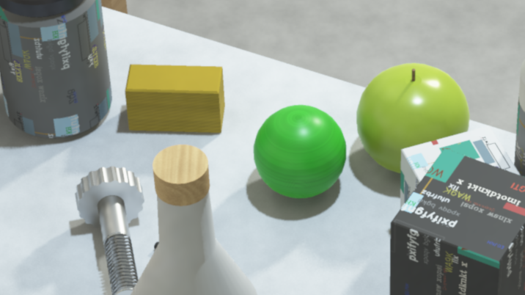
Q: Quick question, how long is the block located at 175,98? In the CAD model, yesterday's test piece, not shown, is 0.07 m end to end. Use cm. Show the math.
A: Depth: about 158.7 cm
Opposite edges: (125, 97), (223, 99)
Size in pixels = sqrt((223 - 125)^2 + (99 - 97)^2) = 98 px
Focal length: about 2160 px
Actual size = depth * size in pixels / focal length = 158.7 * 98 / 2160 = 7.2 cm
